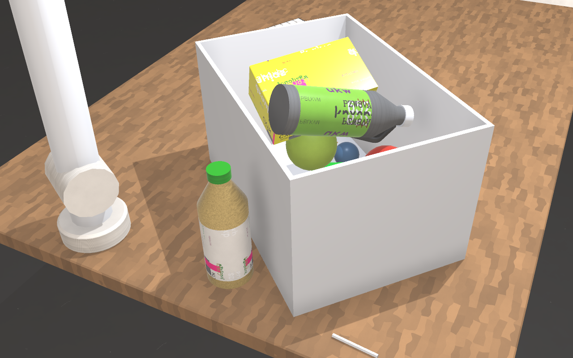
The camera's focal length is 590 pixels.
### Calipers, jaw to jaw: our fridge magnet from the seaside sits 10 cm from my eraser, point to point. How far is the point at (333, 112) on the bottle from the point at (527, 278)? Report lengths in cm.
My estimate is 34.9 cm.

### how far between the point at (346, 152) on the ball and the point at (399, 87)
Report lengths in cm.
Around 15.5 cm, point to point.

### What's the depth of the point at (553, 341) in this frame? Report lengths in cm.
Approximately 178.3 cm.

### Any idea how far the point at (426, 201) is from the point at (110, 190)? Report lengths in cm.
My estimate is 42.6 cm.

